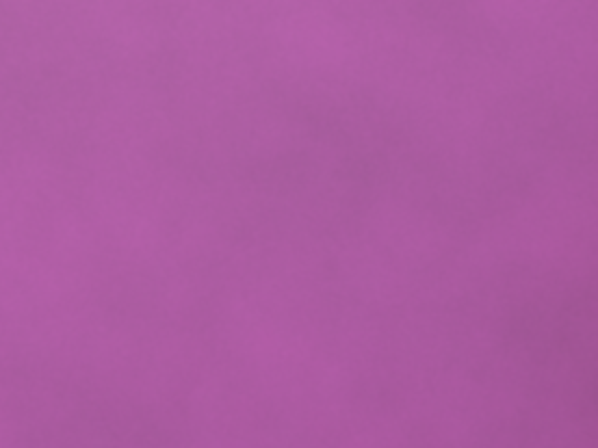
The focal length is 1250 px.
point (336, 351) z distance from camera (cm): 25.6
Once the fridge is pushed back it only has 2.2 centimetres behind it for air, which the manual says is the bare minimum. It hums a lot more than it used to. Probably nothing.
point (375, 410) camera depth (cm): 26
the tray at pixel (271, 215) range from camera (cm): 24.7
